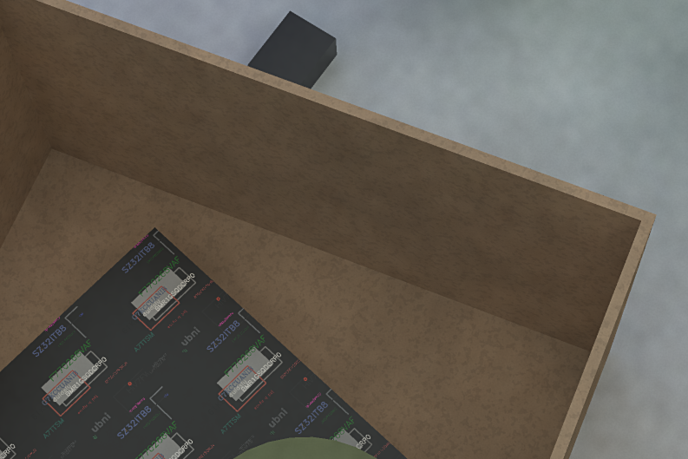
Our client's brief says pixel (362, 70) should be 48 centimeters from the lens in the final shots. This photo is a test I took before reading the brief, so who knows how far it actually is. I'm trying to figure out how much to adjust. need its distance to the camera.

~94 centimeters

